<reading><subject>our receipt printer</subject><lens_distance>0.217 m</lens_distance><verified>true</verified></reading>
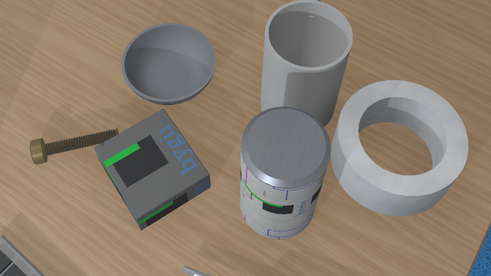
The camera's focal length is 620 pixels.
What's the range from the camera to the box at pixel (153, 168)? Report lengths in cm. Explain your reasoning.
Actual size ≈ 7.3 cm
Edges: (116, 189), (189, 145)
Size in the image = sqrt((189 - 116)^2 + (189 - 145)^2) = 85 px
Distance = focal length * actual size / size in the image = 620 * 7.3 / 85 = 53.2 cm
